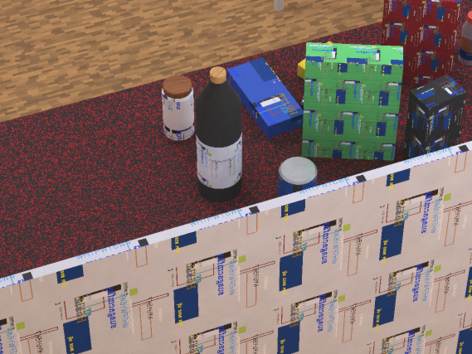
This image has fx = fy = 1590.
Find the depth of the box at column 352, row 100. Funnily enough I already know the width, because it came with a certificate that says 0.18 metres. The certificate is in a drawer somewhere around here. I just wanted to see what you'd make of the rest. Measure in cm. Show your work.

True span ≈ 18.0 cm (from the question)
Edges: (303, 99), (399, 103)
Apparent span = sqrt((399 - 303)^2 + (103 - 99)^2) = 96 px
Depth = focal length * true span / apparent span = 1590 * 18.0 / 96 = 298.1 cm
